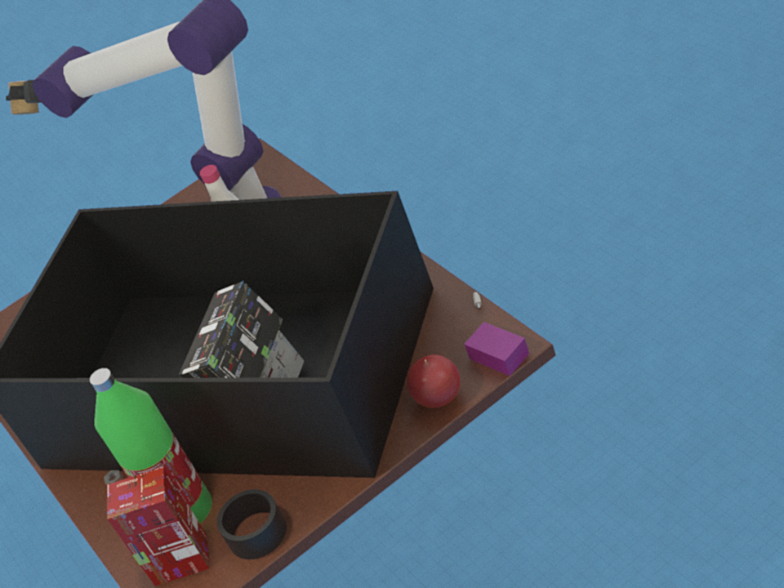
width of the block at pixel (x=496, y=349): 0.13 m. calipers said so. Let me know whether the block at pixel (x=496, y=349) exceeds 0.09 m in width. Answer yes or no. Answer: Yes
